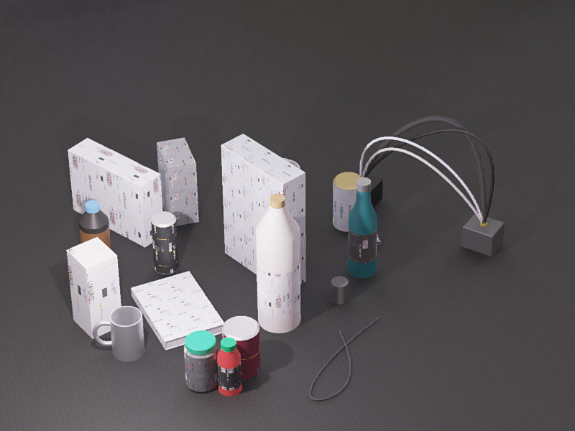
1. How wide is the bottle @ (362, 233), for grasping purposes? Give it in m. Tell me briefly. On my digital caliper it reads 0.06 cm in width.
It looks closer to 0.06 metres, so I'd double-check that 0.06 cm.
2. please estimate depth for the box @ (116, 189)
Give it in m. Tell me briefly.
Around 4.04 metres.
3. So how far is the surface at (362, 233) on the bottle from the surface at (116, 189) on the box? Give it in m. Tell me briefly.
Looks like 0.55 metres.
